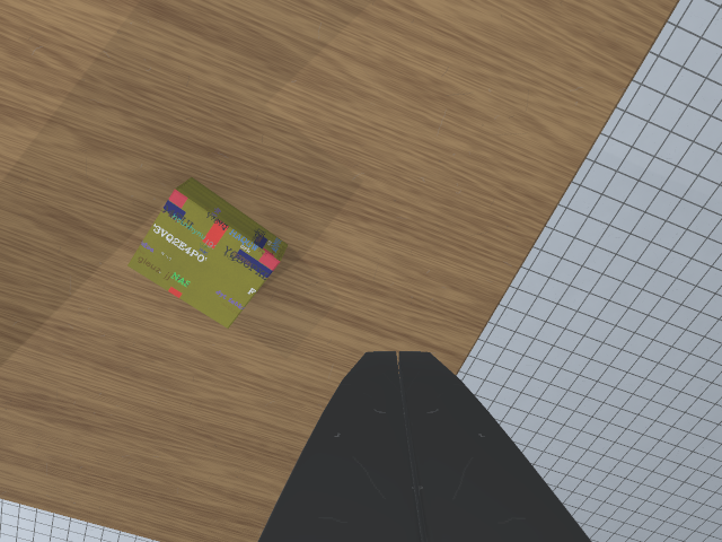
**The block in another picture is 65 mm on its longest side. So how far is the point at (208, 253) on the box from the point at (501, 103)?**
167 mm.

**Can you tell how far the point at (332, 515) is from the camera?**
79 mm.

